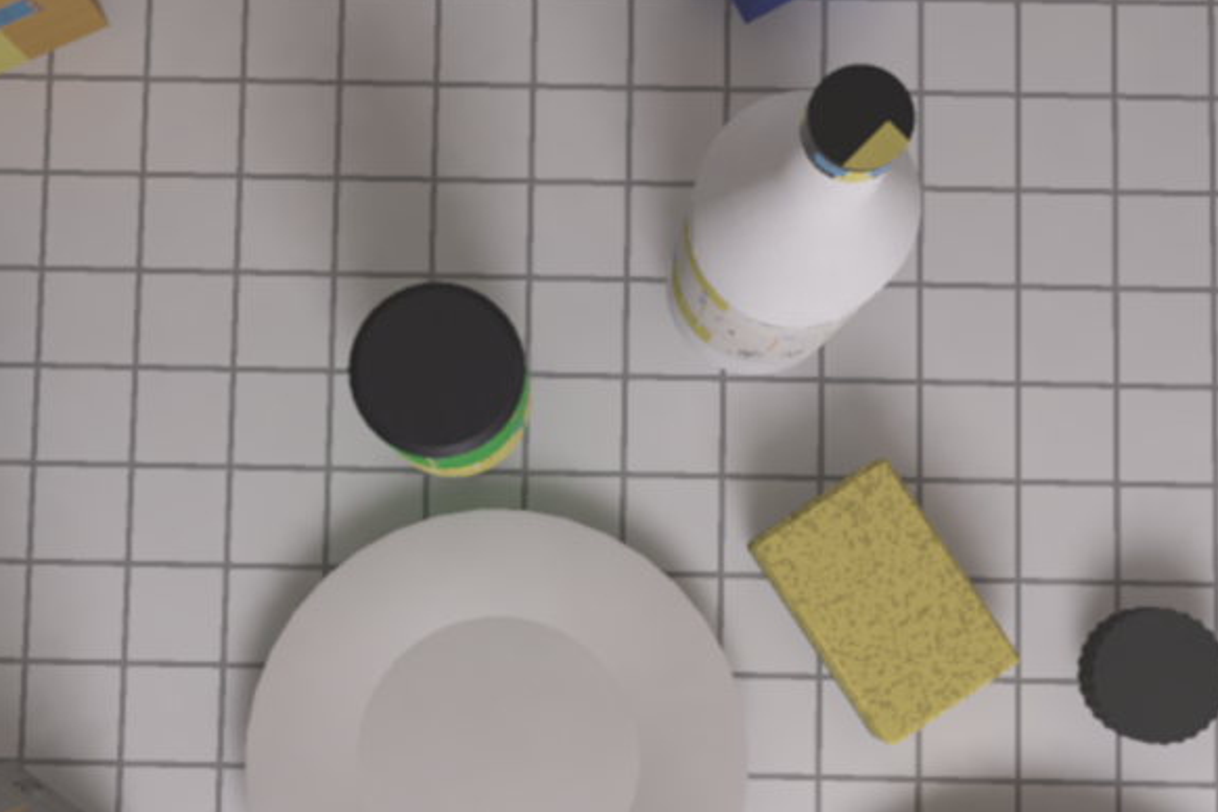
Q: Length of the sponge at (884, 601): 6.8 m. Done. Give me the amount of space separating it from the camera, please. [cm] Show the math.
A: 6.8 m can't be right, so I'll go by the picture.
Actual span ~ 10.1 cm
Endpoints: (813, 498), (953, 706)
Span in the image = sqrt((953 - 813)**2 + (706 - 498)**2) = 251 px
Focal length ~ 1910 px
Distance from the camera = focal length * actual span / span in the image = 1910 * 10.1 / 251 = 76.9 cm
